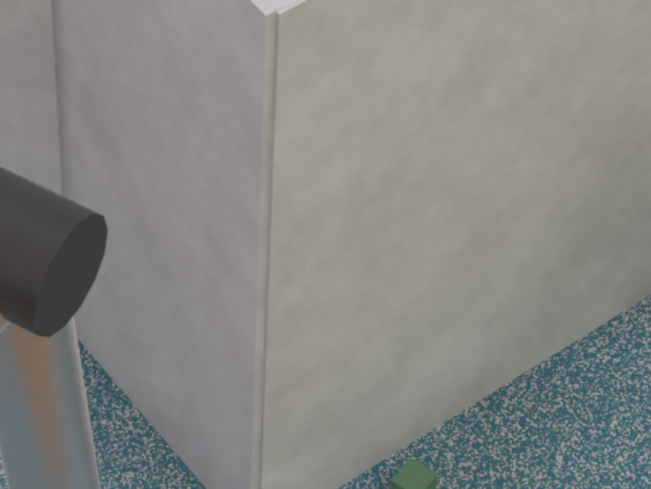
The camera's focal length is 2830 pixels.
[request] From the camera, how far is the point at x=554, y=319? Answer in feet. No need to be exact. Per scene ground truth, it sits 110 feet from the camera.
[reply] It looks closer to 7 feet, so I'd double-check that 110 feet.
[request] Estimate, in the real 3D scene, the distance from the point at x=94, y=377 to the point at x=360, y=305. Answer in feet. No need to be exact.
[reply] ~1 foot
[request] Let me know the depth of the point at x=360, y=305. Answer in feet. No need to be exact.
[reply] ~7 feet
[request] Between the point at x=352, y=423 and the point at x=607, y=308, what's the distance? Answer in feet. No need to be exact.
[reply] ~1 foot
